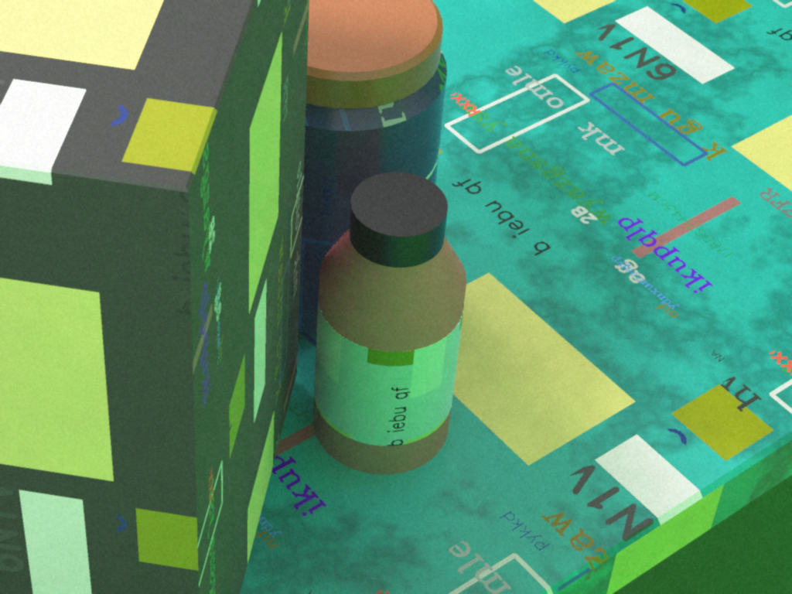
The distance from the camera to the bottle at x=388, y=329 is 55.4 centimetres.
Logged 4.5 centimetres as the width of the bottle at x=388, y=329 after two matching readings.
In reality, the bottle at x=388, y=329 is 4.5 centimetres wide.
